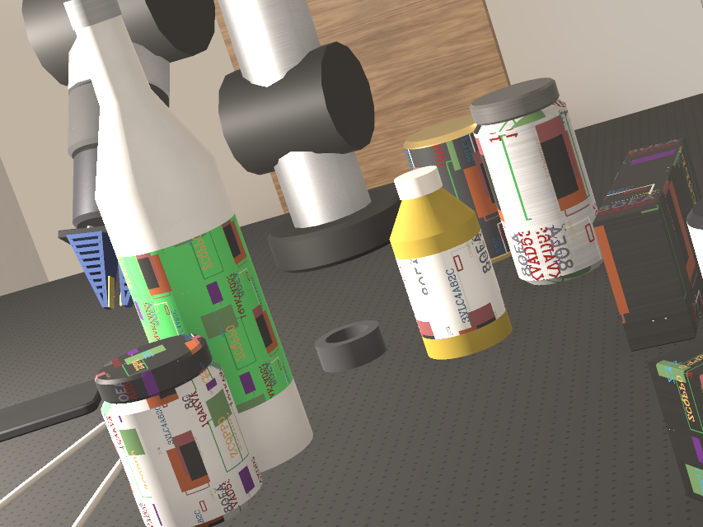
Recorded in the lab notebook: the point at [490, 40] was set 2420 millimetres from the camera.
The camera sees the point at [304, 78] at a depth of 1413 millimetres.
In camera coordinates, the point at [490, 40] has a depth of 2420 millimetres.
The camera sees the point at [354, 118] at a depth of 1447 millimetres.
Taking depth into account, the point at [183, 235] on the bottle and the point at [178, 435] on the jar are 121 millimetres apart.
